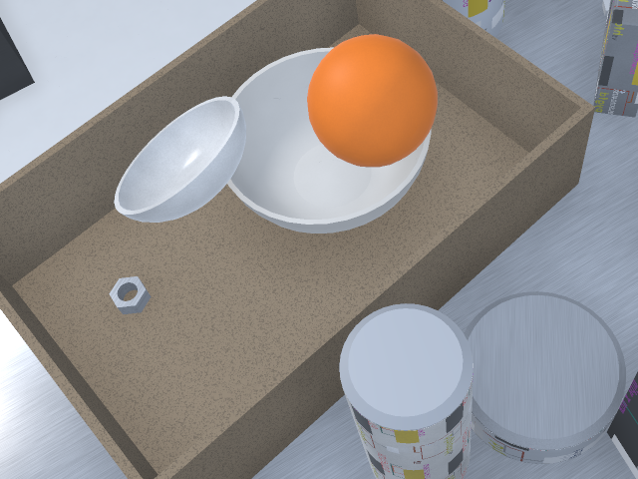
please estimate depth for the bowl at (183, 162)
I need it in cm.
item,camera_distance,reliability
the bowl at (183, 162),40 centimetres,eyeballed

50.5

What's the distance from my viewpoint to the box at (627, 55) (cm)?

48.5

